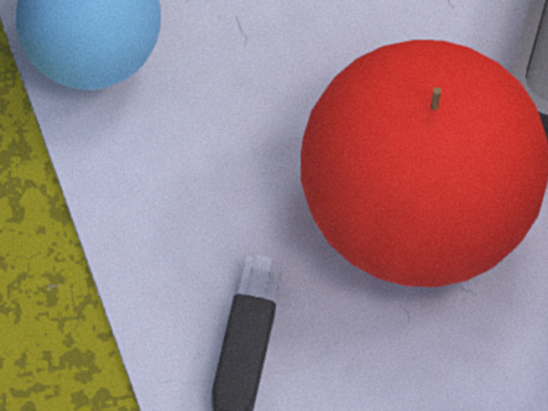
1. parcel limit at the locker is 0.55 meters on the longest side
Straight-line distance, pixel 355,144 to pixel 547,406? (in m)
approx. 0.11 meters
